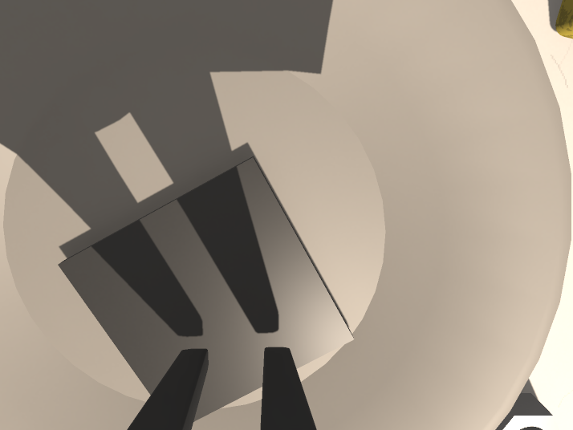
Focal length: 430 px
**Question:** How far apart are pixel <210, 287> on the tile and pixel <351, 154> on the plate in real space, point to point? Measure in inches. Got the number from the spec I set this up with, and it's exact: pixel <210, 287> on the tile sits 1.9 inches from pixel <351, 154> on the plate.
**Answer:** 1.9 inches

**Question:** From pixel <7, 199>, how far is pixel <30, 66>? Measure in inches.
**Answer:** 1.3 inches

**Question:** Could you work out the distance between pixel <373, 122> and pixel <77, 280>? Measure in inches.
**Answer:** 3.2 inches

